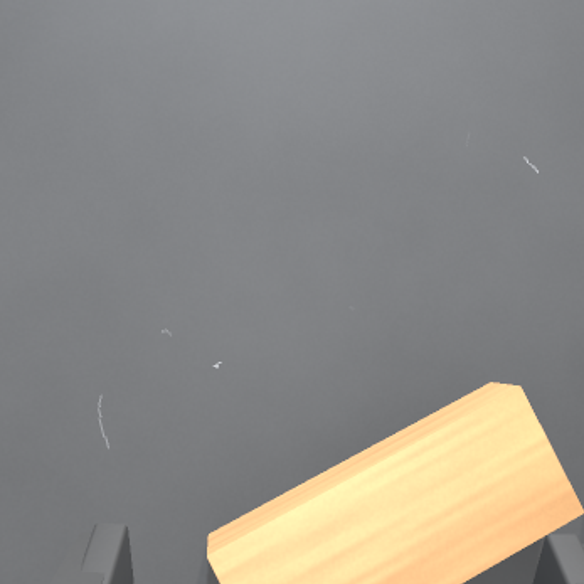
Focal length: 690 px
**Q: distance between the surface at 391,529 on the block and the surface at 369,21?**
Approx. 10.8 centimeters.

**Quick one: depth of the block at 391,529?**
Approx. 13 centimeters.

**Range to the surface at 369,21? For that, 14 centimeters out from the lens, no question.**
14 centimeters.

